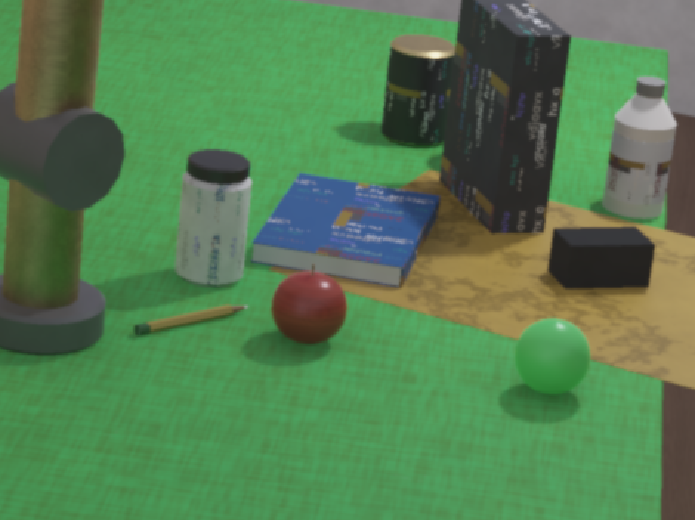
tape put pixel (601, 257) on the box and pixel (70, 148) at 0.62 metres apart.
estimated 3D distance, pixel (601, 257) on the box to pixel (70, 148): 0.62 metres.
